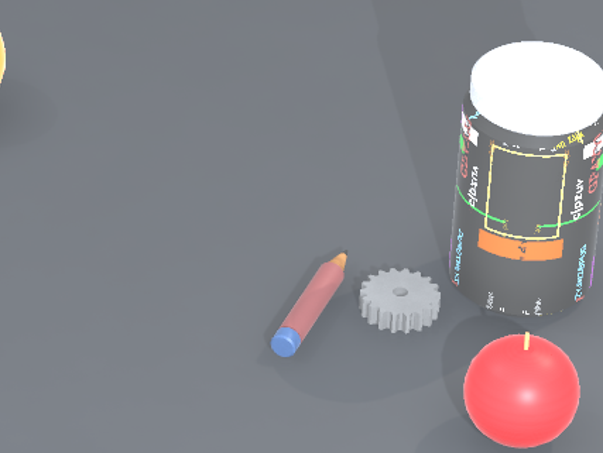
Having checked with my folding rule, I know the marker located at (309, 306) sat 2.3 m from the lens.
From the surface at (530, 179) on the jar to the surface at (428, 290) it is 0.1 m.
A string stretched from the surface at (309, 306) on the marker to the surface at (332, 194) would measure 0.14 m.
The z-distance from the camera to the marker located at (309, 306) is 2.3 m.
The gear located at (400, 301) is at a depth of 2.31 m.
